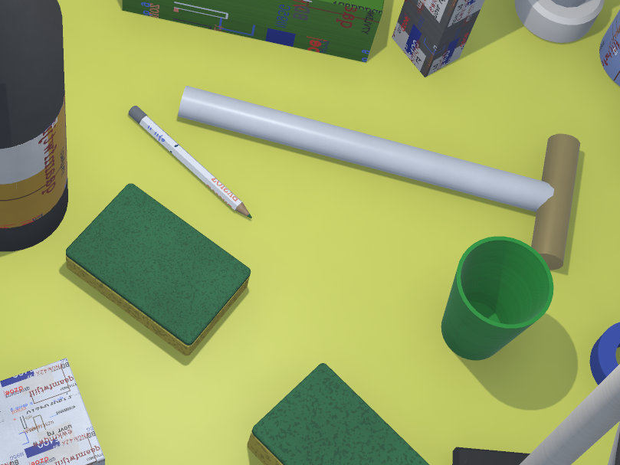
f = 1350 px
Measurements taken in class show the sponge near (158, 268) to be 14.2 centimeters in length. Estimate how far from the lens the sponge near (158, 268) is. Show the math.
Physical size = 14.2 cm (given)
Endpoints: (93, 220), (222, 316)
Apparent size = √((222 − 93)² + (316 − 220)²) = 161 px
Depth = focal length × physical size / apparent size = 1350 × 14.2 / 161 = 119.1 cm
